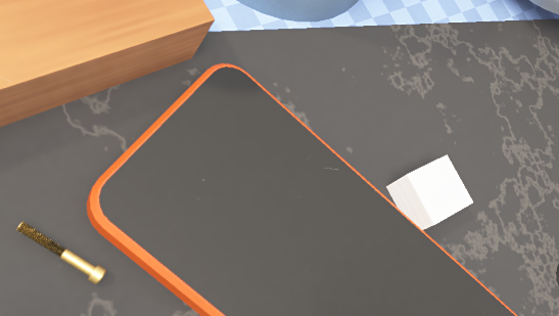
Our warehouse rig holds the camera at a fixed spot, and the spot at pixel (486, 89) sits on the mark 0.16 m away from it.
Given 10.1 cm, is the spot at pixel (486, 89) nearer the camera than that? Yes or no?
no

